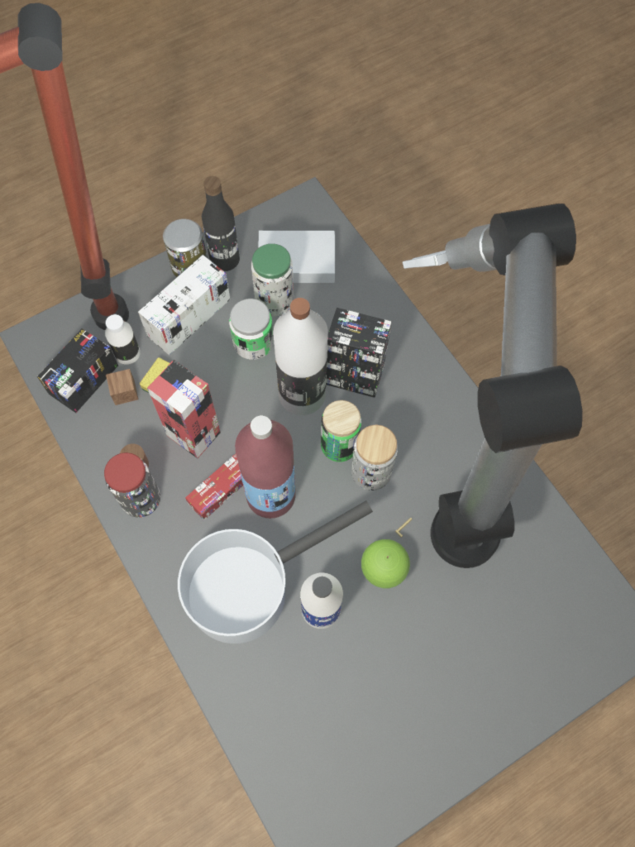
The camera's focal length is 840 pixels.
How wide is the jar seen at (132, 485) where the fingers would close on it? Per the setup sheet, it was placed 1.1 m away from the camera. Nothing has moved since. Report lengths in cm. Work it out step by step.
Distance ≈ 110.0 cm (from the question)
Endpoints: (114, 496), (150, 473)
Apparent size = √((150 − 114)² + (496 − 473)²) = 43 px
Physical size = distance × apparent size ÷ focal length = 110.0 × 43 ÷ 840 = 5.6 cm
